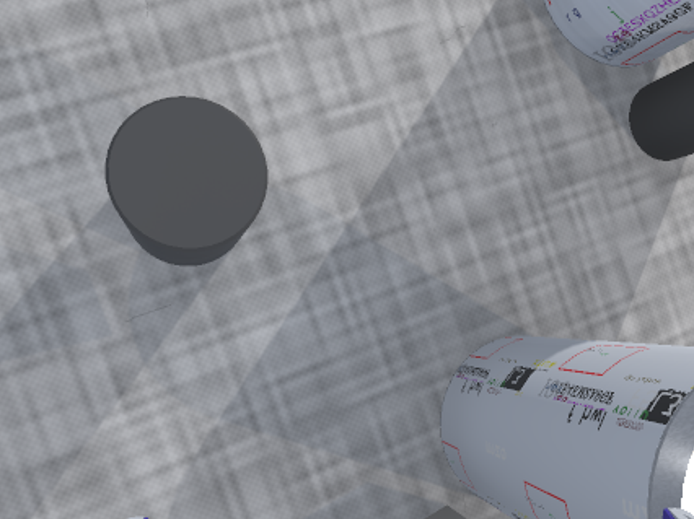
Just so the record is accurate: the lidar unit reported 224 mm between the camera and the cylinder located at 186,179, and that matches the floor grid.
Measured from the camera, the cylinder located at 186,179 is 224 mm away.
